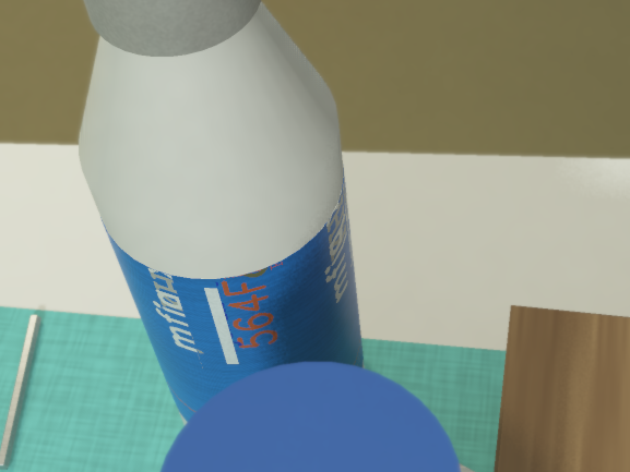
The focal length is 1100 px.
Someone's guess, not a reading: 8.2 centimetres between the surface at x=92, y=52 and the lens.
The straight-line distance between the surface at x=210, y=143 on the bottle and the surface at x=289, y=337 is 5.8 centimetres.
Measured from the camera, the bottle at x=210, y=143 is 19.3 centimetres away.
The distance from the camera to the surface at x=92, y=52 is 144.7 centimetres.
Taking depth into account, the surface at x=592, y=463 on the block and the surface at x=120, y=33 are 13.3 centimetres apart.
